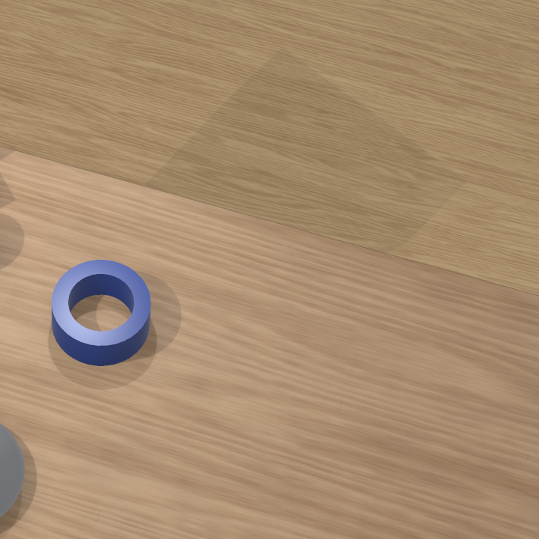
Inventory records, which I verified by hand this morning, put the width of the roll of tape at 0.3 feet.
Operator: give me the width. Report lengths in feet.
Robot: 0.3 feet
